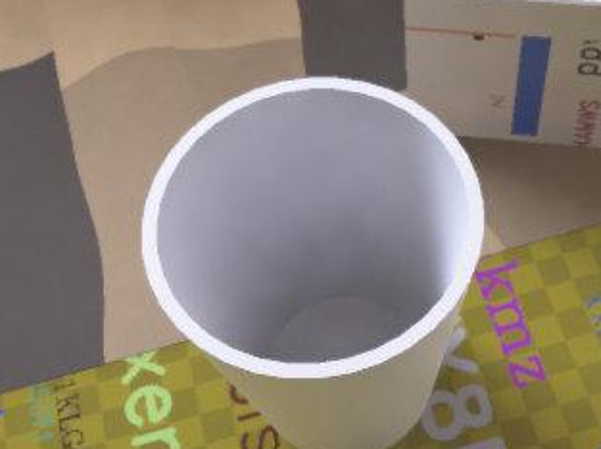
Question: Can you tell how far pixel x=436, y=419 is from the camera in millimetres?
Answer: about 293 millimetres

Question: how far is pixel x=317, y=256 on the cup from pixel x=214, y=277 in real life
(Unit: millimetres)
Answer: about 41 millimetres

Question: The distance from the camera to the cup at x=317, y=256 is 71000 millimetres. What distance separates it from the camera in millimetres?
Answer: I think there's been a mix-up: it looks like 291 millimetres, not 71000 millimetres.

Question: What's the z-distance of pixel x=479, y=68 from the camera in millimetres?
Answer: about 302 millimetres

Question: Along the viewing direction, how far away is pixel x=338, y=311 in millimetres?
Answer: about 307 millimetres

